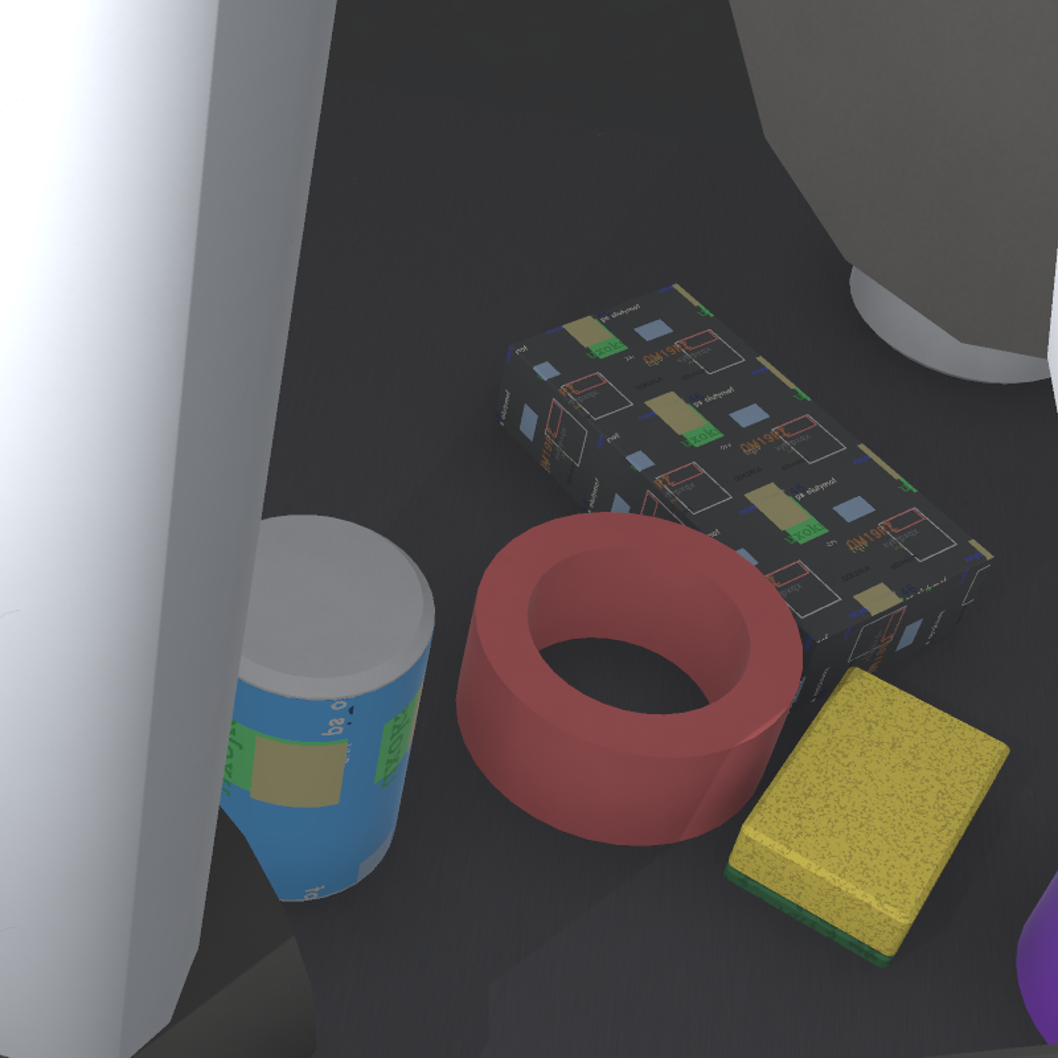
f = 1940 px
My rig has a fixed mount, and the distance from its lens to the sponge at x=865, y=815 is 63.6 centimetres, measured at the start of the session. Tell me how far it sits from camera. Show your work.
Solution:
Depth ~ 63.6 cm (given)
So the depth is 63.6 cm.
